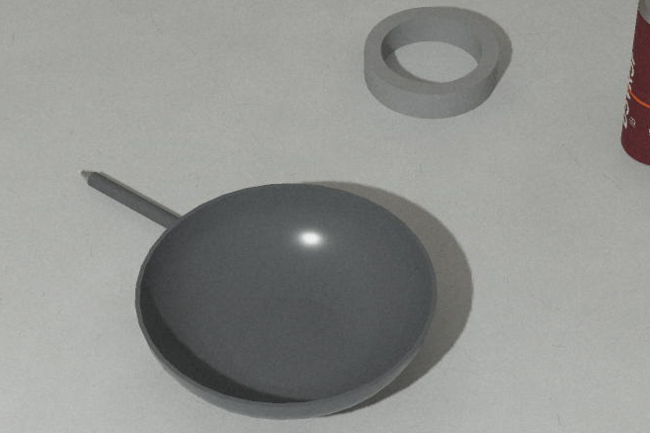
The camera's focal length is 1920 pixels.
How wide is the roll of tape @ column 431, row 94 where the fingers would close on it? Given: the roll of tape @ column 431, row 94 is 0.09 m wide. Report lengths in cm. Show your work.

True span = 9.0 cm (as stated)
So the width is 9.0 cm.
